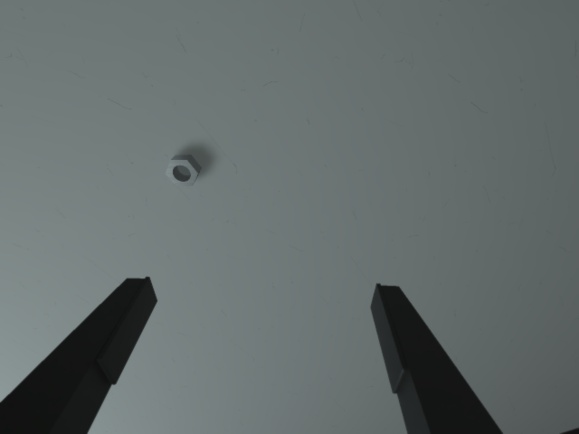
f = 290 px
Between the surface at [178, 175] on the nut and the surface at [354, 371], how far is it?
39.2cm
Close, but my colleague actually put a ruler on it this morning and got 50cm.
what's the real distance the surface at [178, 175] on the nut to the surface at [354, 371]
50cm
